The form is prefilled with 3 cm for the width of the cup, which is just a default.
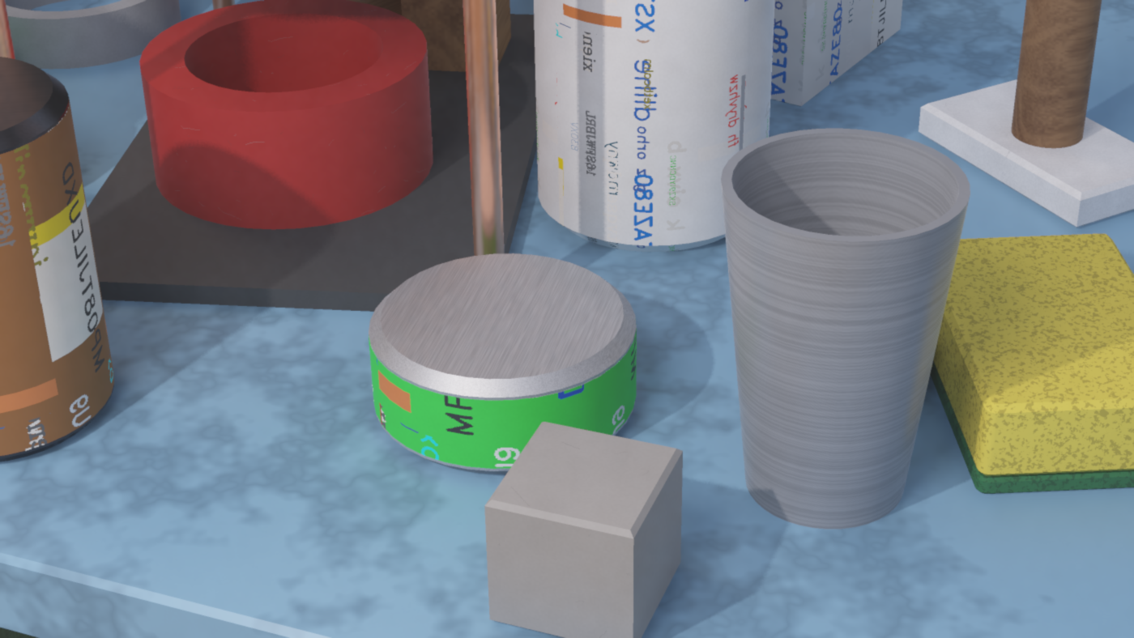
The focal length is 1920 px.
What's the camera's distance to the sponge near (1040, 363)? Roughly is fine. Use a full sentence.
Along the camera's viewing axis, the sponge near (1040, 363) is 58 cm out.
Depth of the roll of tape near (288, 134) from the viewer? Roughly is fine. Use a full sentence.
Seen from the camera, the roll of tape near (288, 134) lies at a depth of 70 cm.
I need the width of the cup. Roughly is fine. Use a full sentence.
The width of the cup is 6 cm.
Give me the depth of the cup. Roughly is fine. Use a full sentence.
The camera is separated from the cup by 52 cm.
